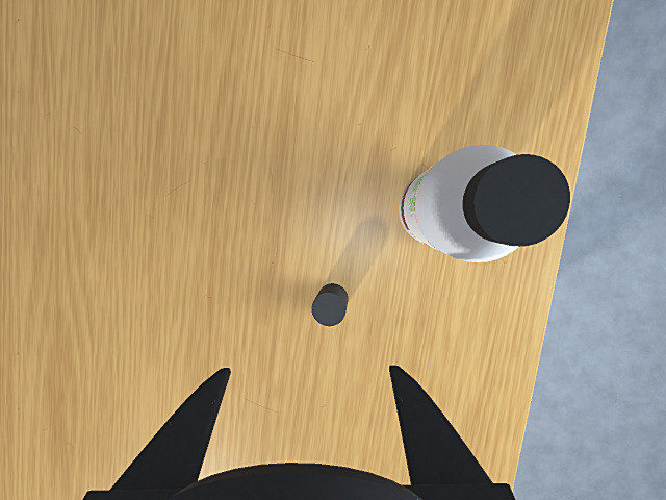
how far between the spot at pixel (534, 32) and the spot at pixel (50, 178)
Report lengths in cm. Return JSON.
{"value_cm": 37.8}
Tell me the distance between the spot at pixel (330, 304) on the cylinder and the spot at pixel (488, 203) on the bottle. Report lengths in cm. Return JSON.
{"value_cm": 13.7}
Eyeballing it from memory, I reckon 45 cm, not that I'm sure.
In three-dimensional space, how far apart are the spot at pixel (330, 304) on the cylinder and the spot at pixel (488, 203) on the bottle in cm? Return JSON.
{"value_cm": 13.7}
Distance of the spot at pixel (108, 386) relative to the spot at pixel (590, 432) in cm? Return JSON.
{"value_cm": 139.9}
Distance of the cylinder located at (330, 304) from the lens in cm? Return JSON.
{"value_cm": 22.2}
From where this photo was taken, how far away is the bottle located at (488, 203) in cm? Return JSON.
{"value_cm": 10.7}
